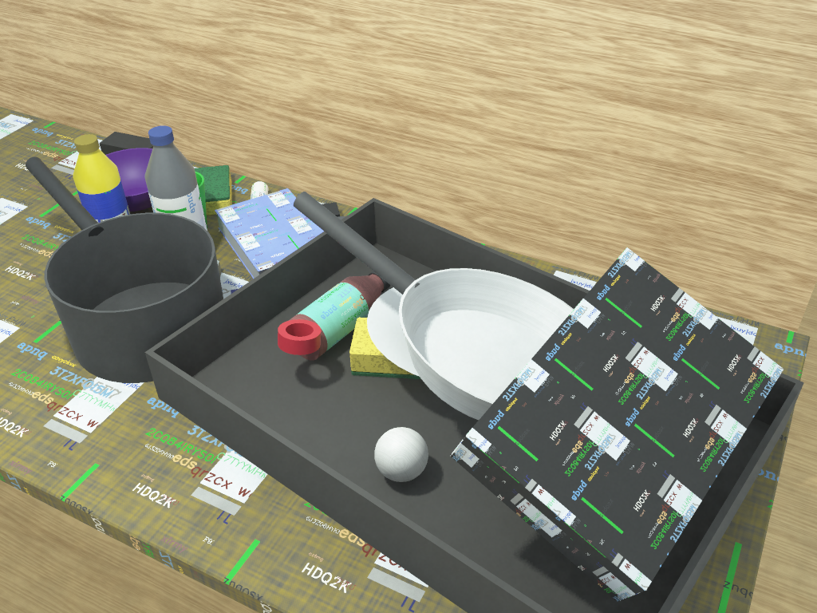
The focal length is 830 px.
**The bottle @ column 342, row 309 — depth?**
101.7cm

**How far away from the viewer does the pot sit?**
112.4cm

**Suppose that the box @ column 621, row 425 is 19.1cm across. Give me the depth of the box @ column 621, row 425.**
73.9cm

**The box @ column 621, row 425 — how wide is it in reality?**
19.1cm

